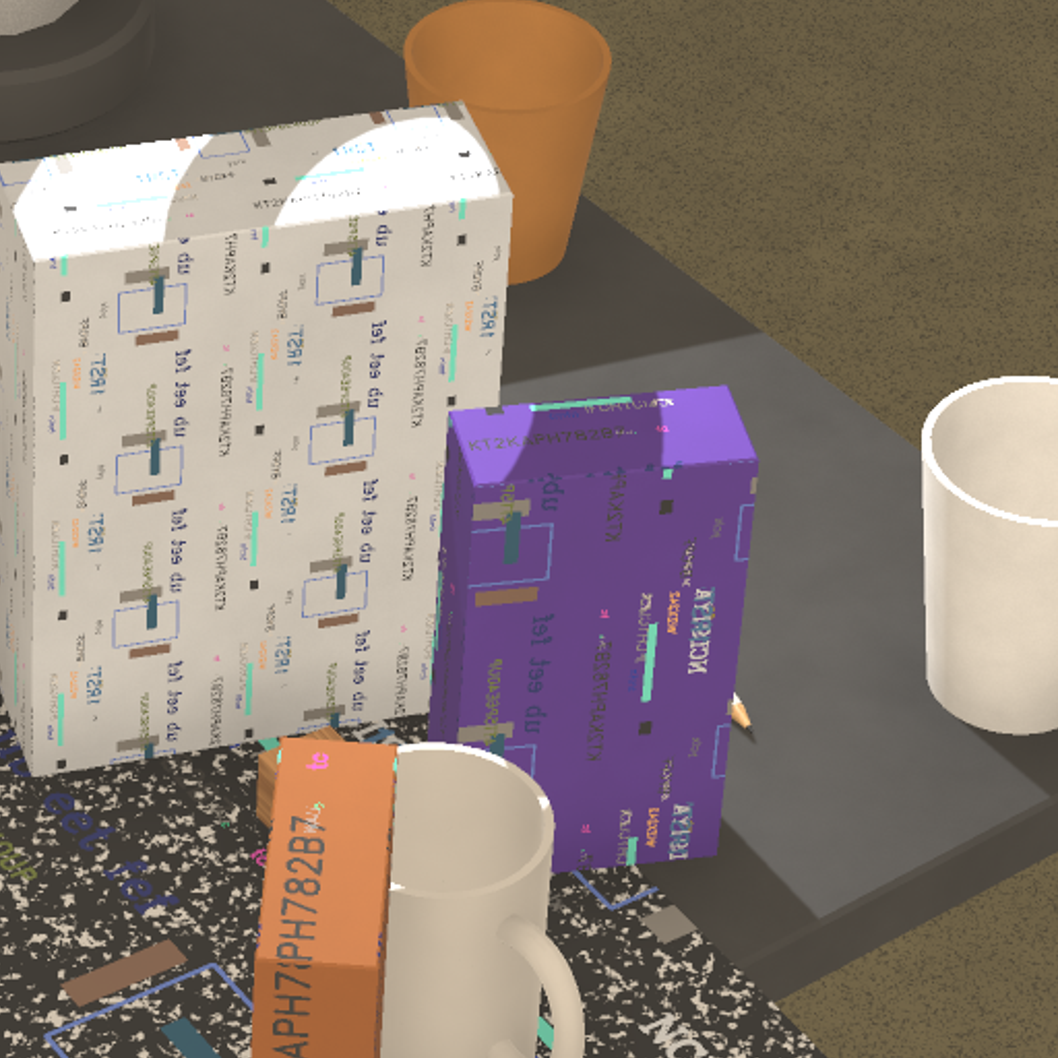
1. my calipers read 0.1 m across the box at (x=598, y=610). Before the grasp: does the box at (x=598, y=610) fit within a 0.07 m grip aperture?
no
